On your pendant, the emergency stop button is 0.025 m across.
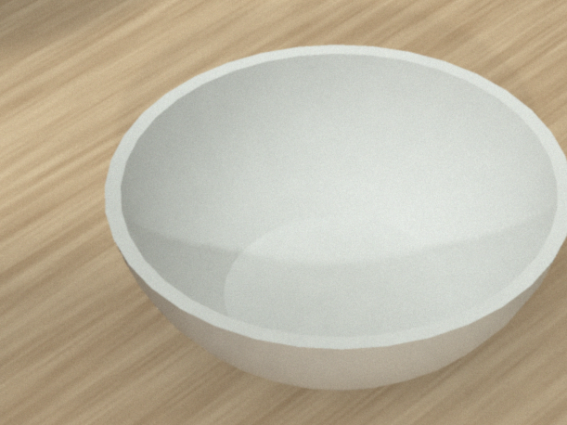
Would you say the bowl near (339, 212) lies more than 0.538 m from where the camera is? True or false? false
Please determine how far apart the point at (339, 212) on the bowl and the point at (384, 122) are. 0.021 m
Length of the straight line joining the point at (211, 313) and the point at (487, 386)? 0.061 m
